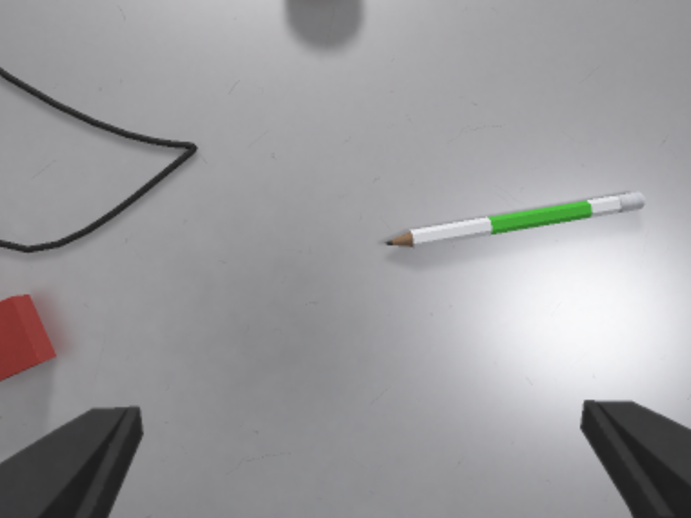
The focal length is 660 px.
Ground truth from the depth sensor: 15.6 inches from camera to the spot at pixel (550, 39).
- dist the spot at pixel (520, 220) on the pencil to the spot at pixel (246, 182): 6.3 inches
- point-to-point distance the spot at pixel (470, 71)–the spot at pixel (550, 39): 2.1 inches
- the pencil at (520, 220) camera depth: 15.1 inches
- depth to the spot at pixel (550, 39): 15.6 inches
